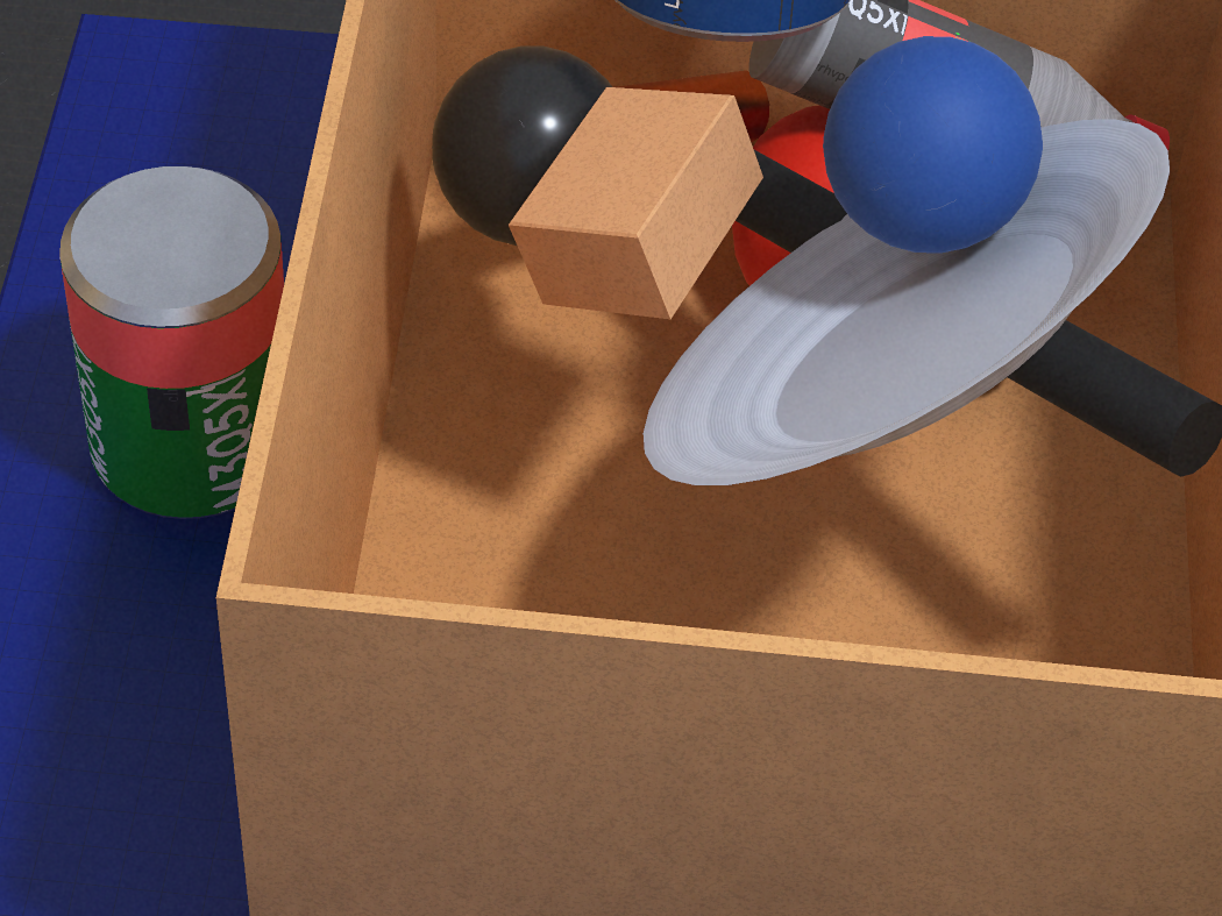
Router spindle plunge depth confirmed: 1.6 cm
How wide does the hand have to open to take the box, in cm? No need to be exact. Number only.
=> 6
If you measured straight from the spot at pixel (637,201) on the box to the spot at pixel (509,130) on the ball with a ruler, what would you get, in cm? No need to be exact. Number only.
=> 7
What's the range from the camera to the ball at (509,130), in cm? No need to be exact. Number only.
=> 93
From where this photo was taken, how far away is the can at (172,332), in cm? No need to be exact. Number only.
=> 95
